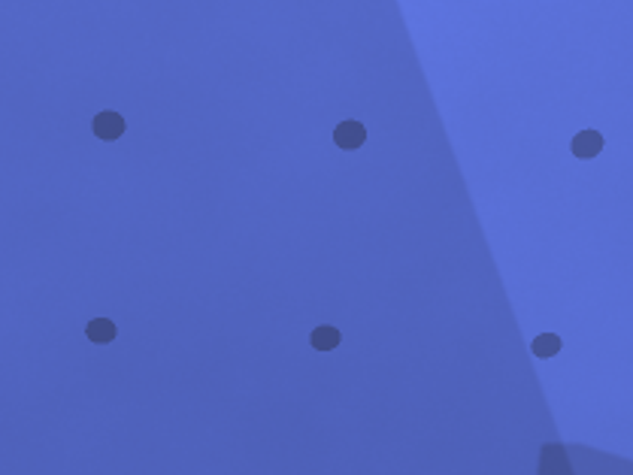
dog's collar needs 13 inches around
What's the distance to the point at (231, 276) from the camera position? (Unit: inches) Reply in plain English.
Looks like 8.6 inches.
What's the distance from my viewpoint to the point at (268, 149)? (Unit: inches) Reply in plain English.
About 8.2 inches from the camera.
